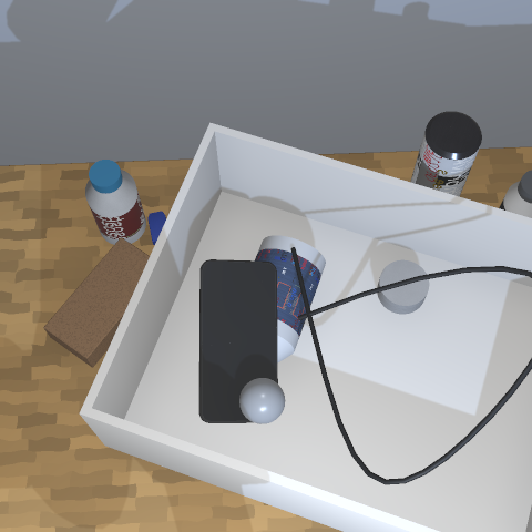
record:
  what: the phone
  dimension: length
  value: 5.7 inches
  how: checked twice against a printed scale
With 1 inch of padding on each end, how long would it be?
7.7 inches

